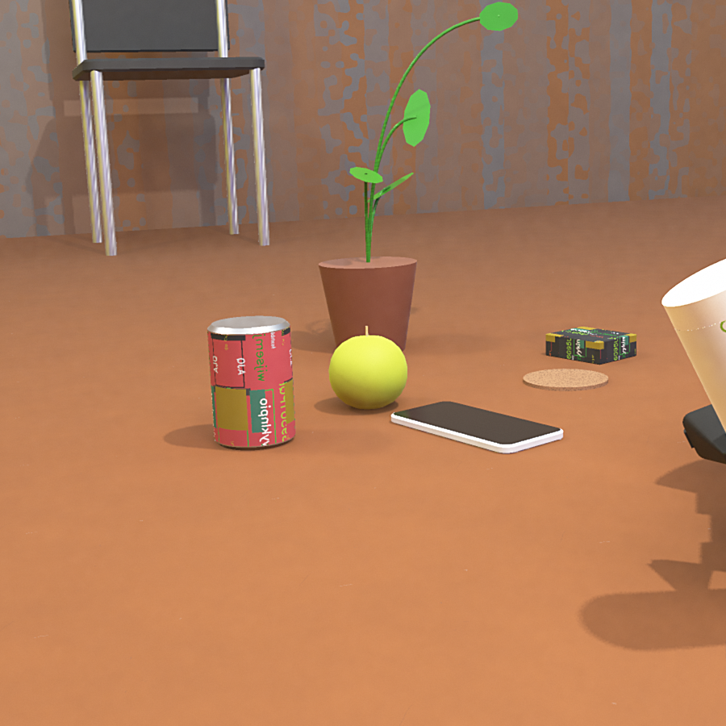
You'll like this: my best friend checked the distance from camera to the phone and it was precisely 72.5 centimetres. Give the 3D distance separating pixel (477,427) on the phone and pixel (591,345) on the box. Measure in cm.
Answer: 24 centimetres.
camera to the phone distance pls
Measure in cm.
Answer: 72.5 centimetres.
